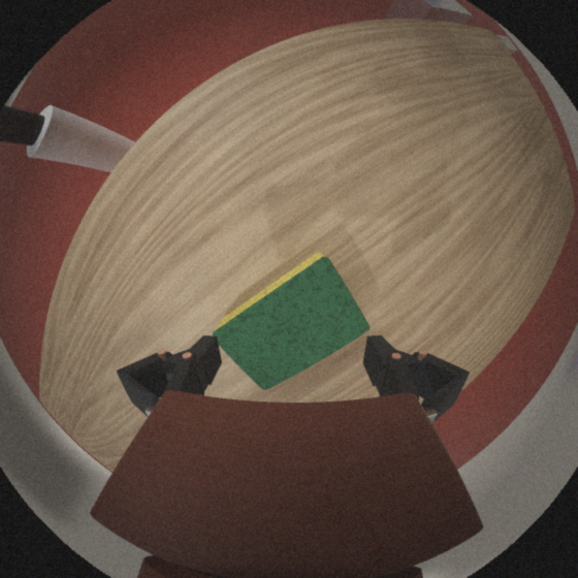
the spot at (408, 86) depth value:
12.1 centimetres
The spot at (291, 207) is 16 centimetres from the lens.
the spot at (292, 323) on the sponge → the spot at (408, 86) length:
26.9 centimetres
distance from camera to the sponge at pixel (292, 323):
15.2 centimetres
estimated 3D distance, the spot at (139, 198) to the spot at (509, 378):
277.7 centimetres
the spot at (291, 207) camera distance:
16 centimetres
